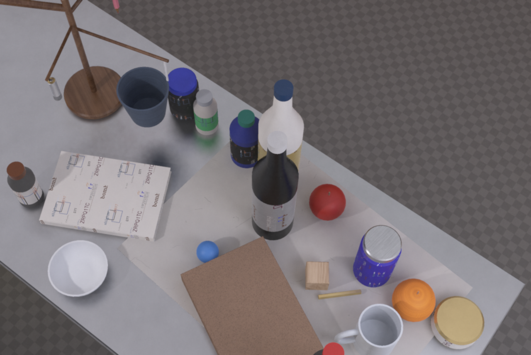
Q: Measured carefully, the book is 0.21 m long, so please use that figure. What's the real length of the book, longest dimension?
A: 0.21 m.
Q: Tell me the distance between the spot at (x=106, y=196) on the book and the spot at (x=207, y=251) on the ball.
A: 0.22 m
